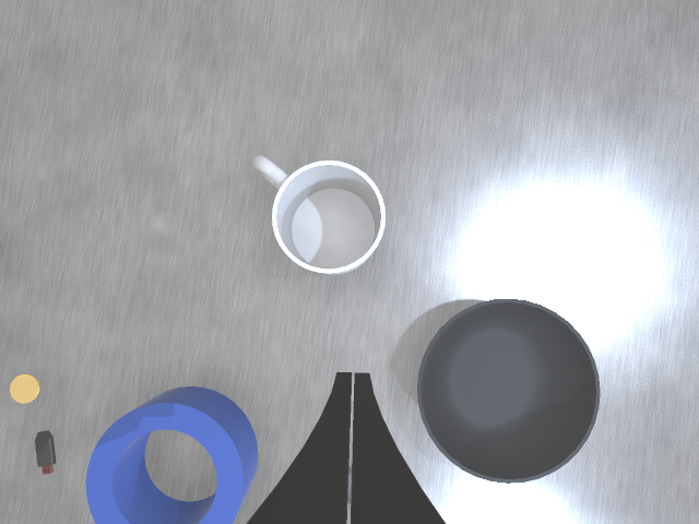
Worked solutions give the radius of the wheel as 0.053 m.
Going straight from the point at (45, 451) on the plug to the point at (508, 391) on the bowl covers 0.387 m.
